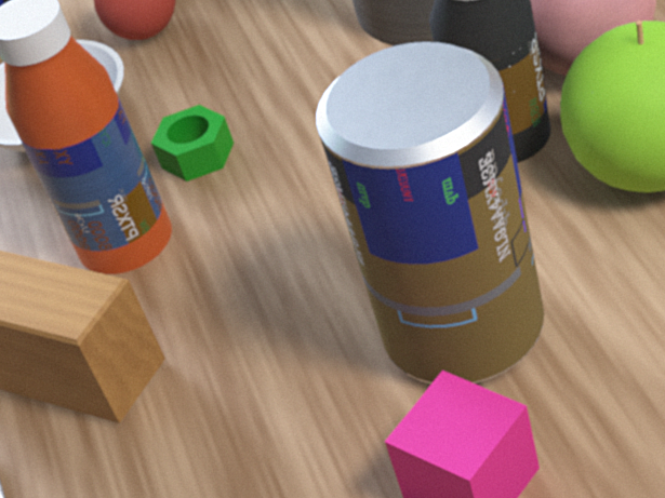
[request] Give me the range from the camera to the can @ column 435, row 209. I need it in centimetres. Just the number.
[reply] 49.7
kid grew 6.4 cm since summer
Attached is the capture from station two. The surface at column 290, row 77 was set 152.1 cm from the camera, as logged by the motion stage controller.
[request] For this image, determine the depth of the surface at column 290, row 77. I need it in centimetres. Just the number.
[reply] 152.1
